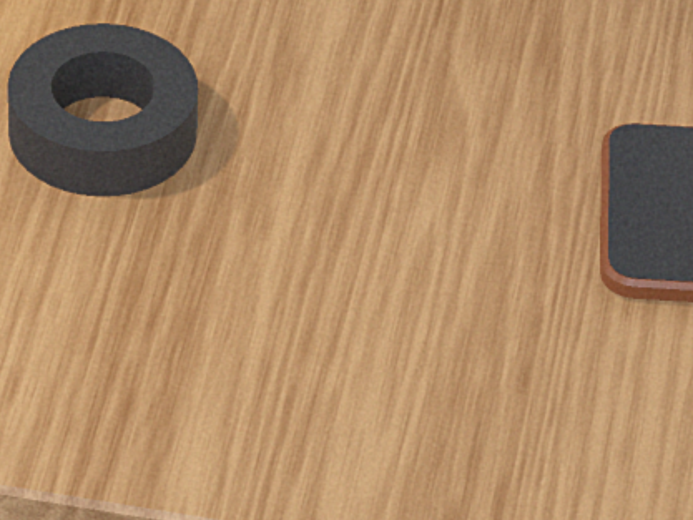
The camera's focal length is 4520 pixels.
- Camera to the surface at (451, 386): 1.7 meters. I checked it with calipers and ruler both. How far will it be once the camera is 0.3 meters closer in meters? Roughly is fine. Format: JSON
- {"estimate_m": 1.4}
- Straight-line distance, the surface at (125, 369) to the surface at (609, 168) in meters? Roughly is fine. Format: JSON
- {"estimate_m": 0.2}
